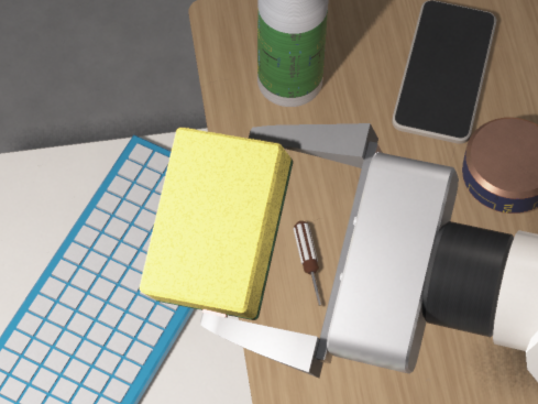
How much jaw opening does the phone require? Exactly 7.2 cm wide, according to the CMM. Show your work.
Real size ≈ 7.2 cm (given)
There's nothing to calculate: the width is 7.2 cm.
